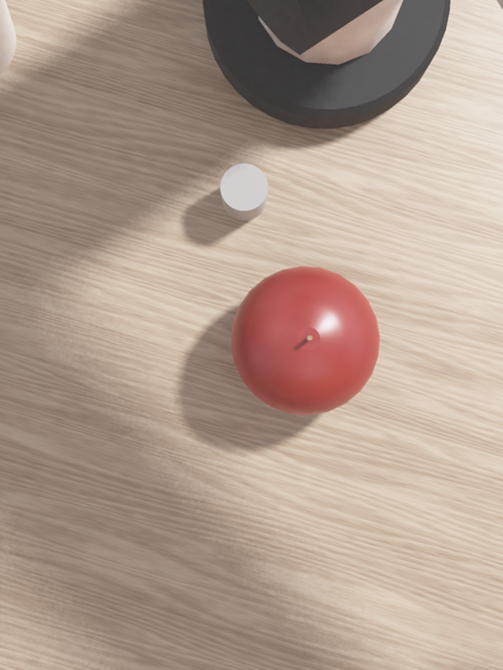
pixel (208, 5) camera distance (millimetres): 600
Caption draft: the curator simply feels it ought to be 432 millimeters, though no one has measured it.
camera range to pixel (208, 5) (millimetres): 600
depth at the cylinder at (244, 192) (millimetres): 592
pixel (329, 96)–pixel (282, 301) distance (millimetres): 129
